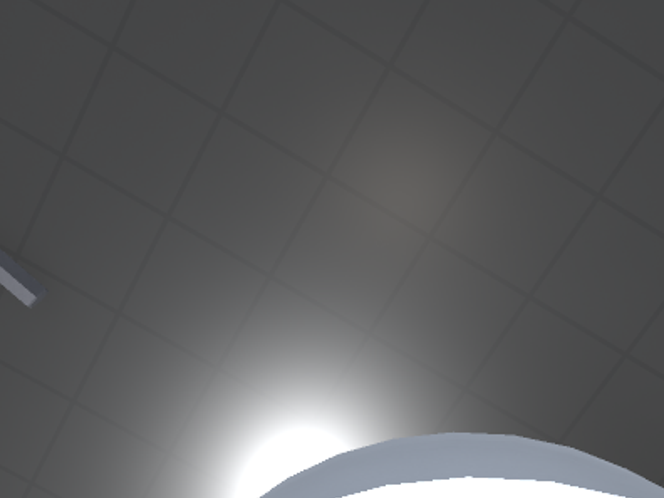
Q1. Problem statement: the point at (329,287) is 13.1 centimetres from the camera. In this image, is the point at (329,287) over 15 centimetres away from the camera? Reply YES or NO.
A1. NO

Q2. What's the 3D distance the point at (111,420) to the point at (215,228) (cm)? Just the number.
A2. 5

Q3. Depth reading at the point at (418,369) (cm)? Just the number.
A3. 13.3

